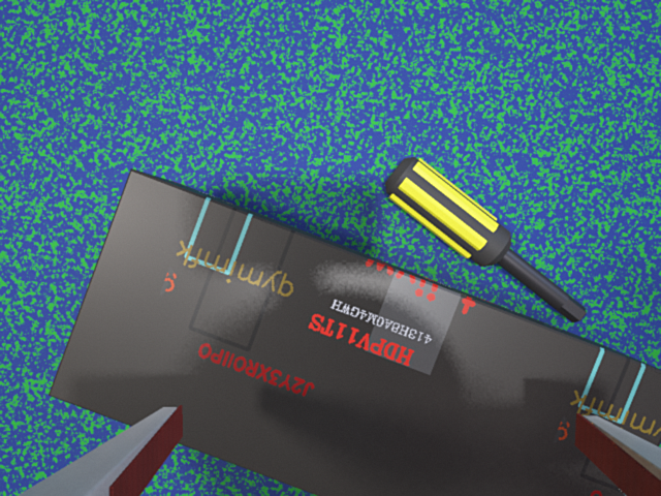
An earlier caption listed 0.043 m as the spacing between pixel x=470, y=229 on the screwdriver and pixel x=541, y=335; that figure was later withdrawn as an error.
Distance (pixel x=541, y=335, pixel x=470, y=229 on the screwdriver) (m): 0.05
